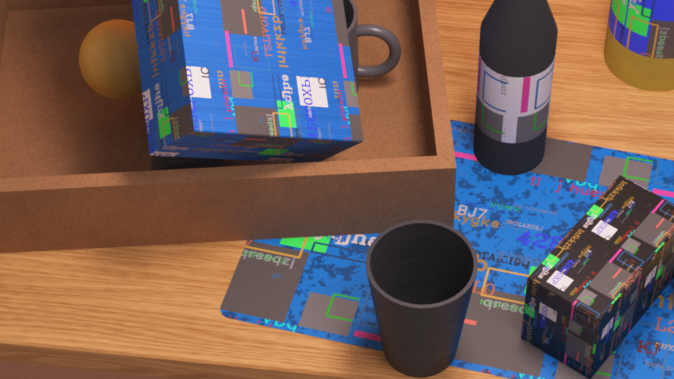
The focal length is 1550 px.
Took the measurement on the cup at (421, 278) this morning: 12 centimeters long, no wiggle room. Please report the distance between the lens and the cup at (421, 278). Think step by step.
Real size = 12.0 cm (from the question)
Endpoints: (412, 220), (444, 370)
Size in pixels = √((444 - 412)² + (370 - 220)²) = 153 px
Depth = focal length · real size / size in pixels = 1550 · 12.0 / 153 = 121.6 cm
